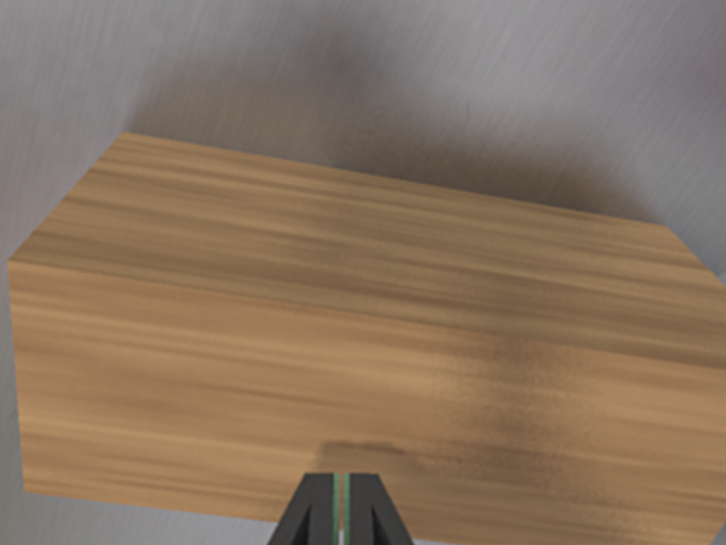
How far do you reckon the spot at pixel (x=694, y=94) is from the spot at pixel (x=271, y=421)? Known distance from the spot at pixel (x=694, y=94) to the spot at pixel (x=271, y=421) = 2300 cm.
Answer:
That 2300 cm doesn't fit this picture. I'd estimate 11.7 cm.
